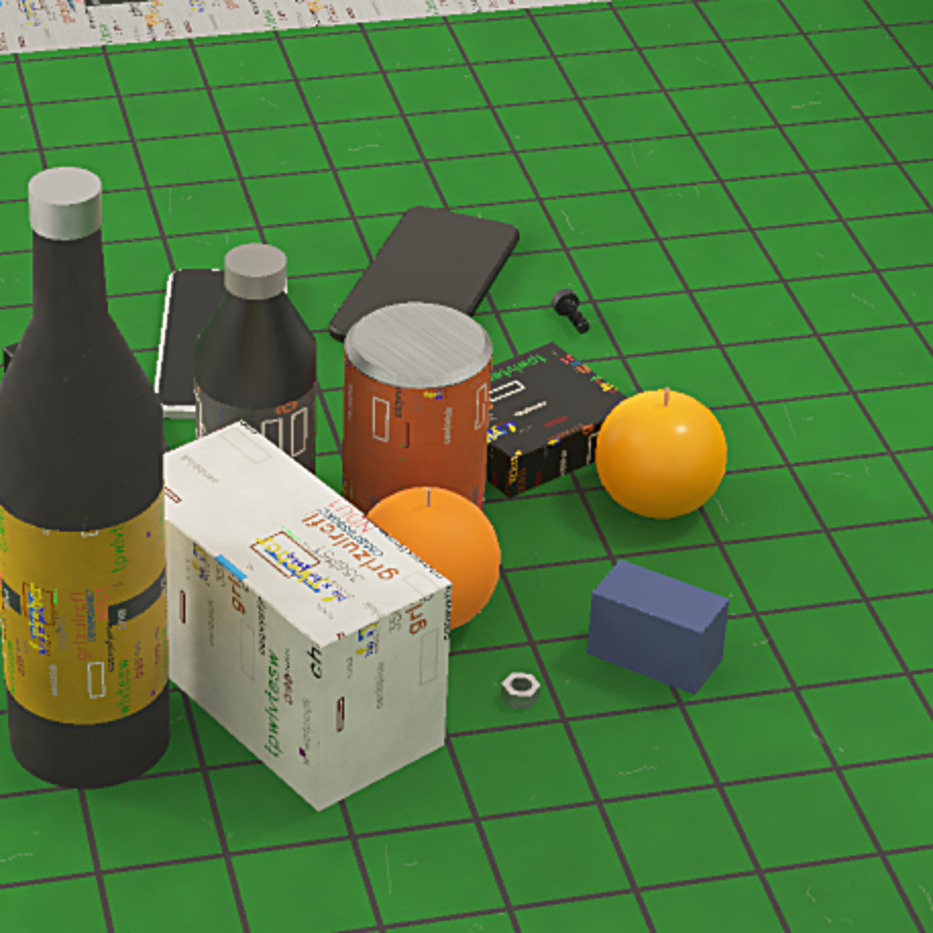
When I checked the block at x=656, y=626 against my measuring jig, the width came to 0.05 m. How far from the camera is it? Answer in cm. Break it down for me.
True span = 5.0 cm (as stated)
Edges: (591, 602), (721, 650)
Span in pixels = sqrt((721 - 591)^2 + (650 - 602)^2) = 139 px
Focal length ≈ 2910 px
Distance from the camera = focal length * true span / span in pixels = 2910 * 5.0 / 139 = 104.7 cm
